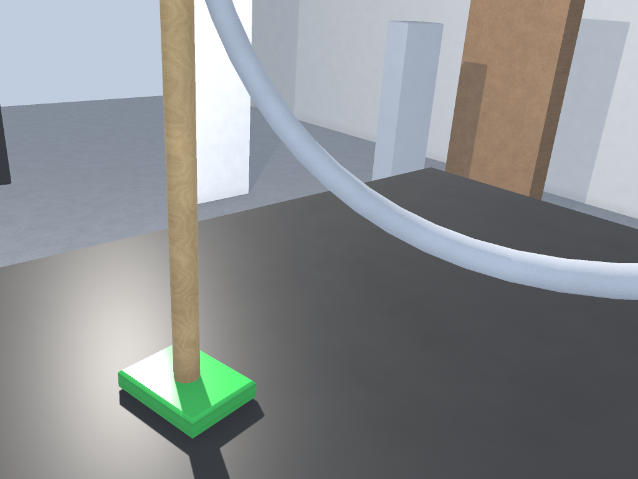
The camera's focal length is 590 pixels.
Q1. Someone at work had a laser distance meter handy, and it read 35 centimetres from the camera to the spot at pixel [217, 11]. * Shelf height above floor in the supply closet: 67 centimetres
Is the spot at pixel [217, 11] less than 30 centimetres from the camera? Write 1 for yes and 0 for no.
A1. 0

